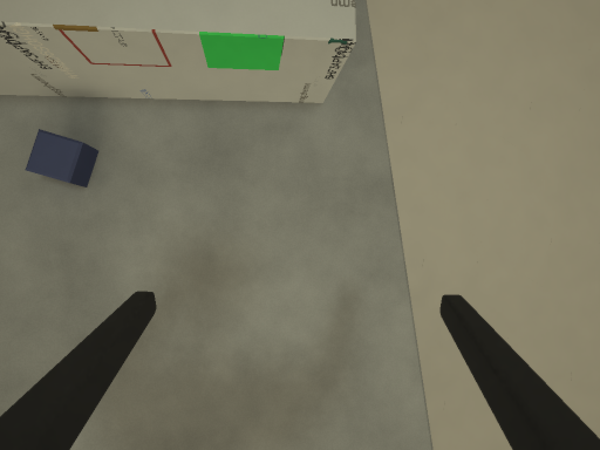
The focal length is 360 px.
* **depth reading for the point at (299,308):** 23.7 centimeters
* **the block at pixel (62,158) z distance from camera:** 19.8 centimeters
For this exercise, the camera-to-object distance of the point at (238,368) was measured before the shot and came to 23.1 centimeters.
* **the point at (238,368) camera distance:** 23.1 centimeters
